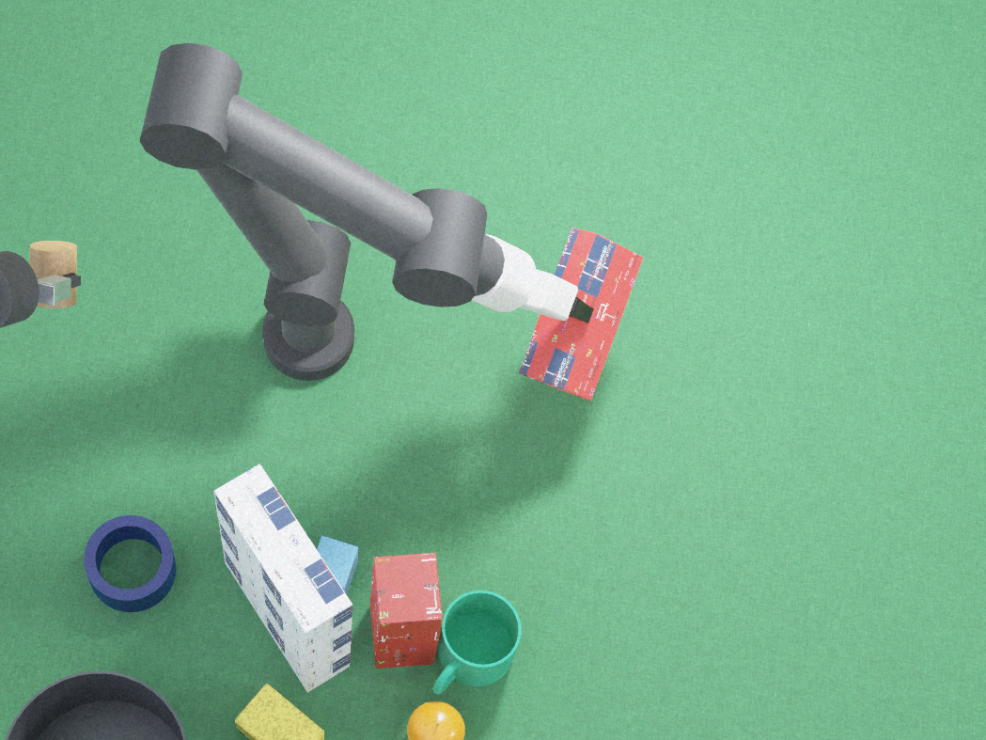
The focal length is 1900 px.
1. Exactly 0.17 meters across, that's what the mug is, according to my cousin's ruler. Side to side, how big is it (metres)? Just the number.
0.17
